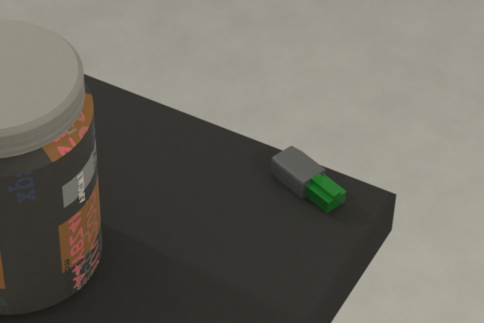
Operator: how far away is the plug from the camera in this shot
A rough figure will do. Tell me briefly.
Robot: The depth is 69 cm.
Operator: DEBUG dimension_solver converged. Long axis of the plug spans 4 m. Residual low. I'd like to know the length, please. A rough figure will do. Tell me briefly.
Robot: It looks closer to 4 cm, so I'd double-check that 4 m.
